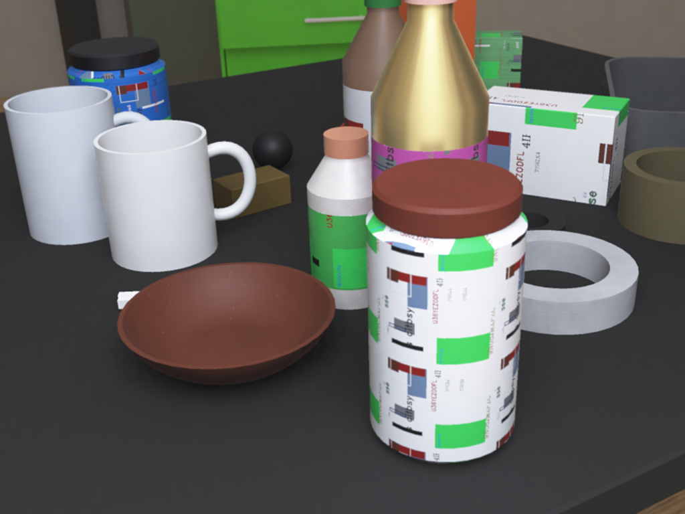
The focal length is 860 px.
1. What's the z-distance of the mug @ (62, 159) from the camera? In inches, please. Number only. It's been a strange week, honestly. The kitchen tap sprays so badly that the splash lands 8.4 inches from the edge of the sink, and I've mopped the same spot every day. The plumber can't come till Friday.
26.9
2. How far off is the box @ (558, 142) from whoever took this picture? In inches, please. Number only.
29.4
